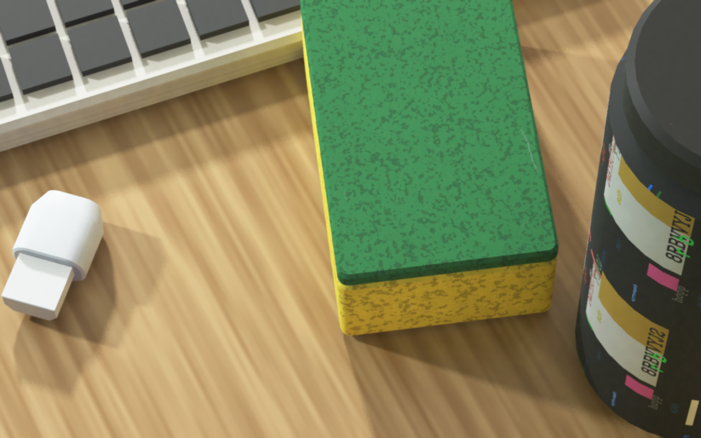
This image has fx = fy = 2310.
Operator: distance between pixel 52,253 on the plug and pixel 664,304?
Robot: approx 7.5 in
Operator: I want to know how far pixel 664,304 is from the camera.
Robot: That's 23.2 in.
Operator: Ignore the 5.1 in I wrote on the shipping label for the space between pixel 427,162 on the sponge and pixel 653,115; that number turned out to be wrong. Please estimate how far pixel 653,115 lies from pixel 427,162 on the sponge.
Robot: It comes to 5.3 in.
